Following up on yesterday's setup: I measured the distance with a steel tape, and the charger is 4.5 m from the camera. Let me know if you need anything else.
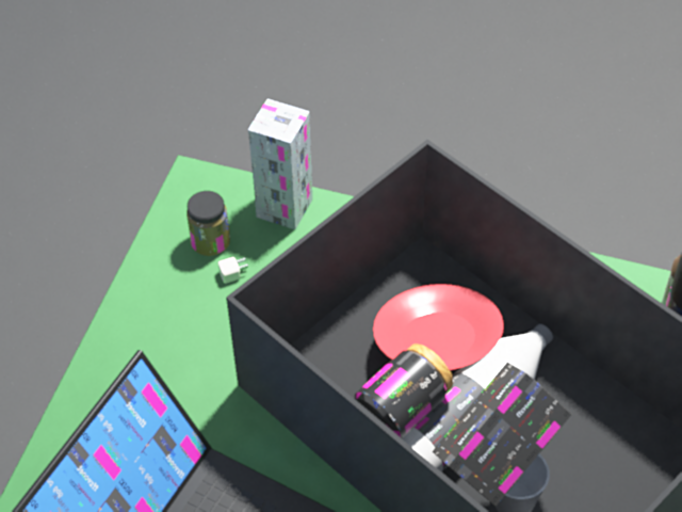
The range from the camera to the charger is 4.5 m.
